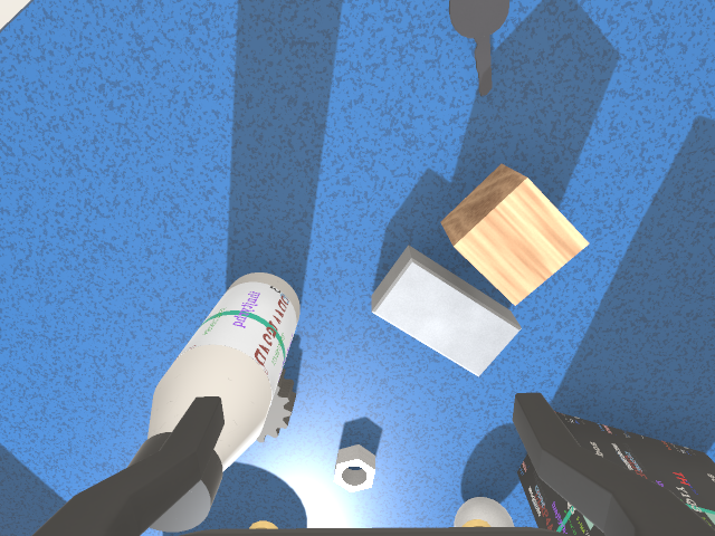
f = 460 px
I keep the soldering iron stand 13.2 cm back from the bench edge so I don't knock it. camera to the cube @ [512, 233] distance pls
21.3 cm
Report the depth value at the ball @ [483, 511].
30.1 cm
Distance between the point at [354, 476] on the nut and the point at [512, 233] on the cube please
20.3 cm
